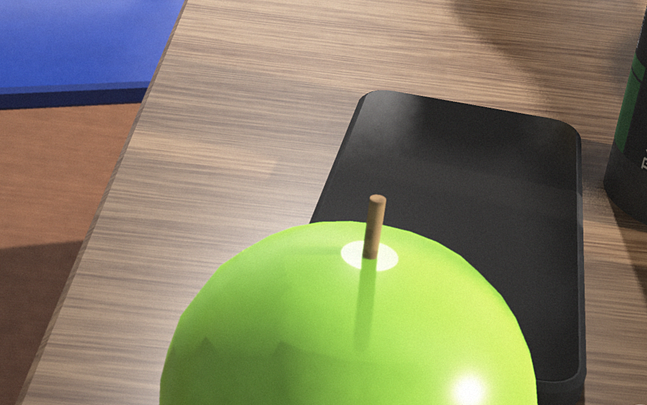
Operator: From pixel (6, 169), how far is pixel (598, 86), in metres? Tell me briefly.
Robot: The segment joining pixel (6, 169) and pixel (598, 86) has a length of 1.917 m.
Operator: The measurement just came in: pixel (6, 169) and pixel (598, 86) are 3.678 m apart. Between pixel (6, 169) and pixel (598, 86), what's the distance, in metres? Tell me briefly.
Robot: A string stretched from pixel (6, 169) to pixel (598, 86) would measure 3.678 m.
